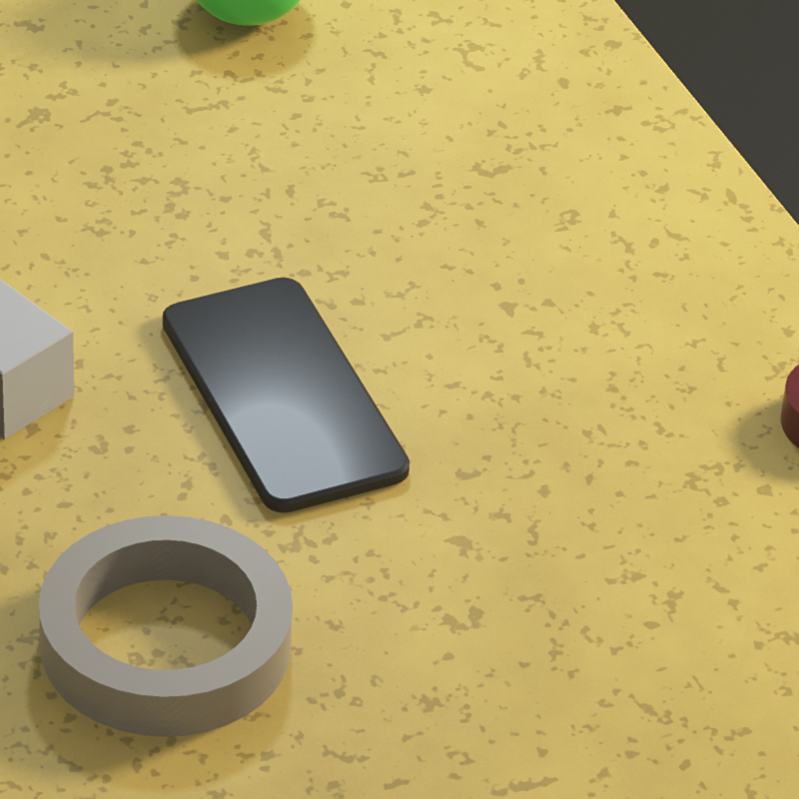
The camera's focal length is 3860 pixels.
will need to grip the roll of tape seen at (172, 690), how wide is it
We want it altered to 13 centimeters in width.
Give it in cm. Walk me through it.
Depth ~ 159.6 cm
Endpoints: (39, 626), (292, 626)
Size in pixels = 292 - 39 = 253 px
Actual size = depth * size in pixels / focal length = 159.6 * 253 / 3860 = 10.5 cm
